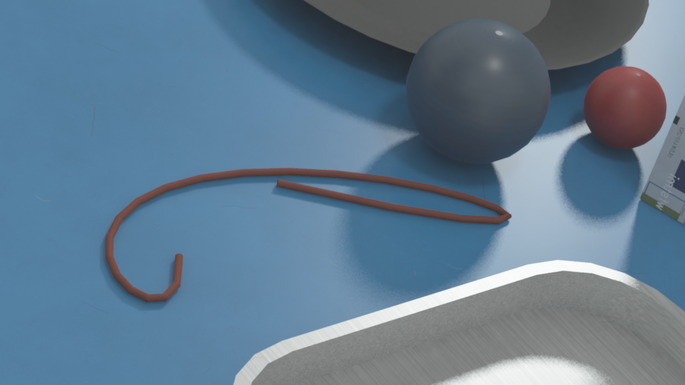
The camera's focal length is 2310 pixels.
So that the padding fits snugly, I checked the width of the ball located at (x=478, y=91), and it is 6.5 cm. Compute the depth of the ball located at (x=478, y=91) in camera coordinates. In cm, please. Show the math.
Physical size = 6.5 cm (given)
Endpoints: (409, 68), (546, 113)
Size in the image = sqrt((546 - 409)^2 + (113 - 68)^2) = 144 px
Distance from the camera = focal length * physical size / size in the image = 2310 * 6.5 / 144 = 104.3 cm
